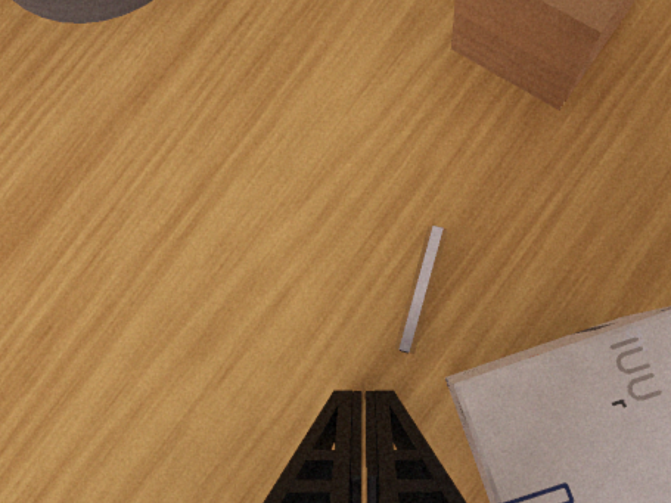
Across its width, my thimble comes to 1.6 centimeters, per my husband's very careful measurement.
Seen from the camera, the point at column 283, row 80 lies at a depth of 14.8 centimeters.
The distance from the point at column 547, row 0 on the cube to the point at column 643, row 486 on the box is 9 centimeters.
